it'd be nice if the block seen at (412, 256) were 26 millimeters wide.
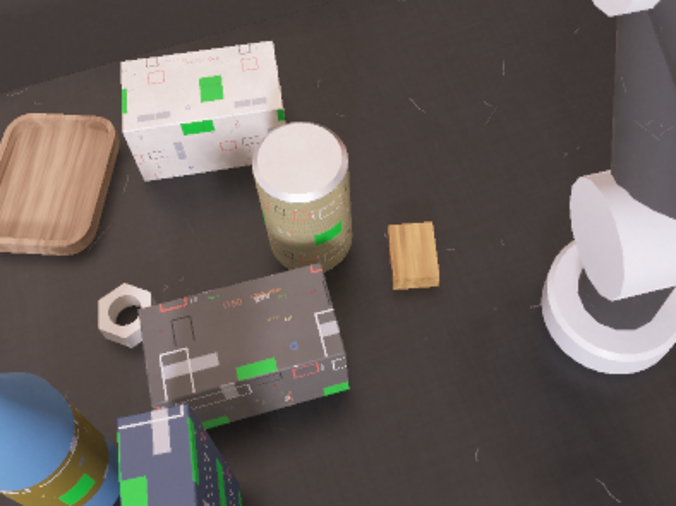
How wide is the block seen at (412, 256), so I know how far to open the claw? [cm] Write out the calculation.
Depth ≈ 65.9 cm
Opposite edges: (390, 257), (434, 253)
Apparent size = √((434 − 390)² + (257 − 253)²) = 44 px
Focal length ≈ 850 px
Real size = depth × apparent size ÷ focal length = 65.9 × 44 ÷ 850 = 3.4 cm
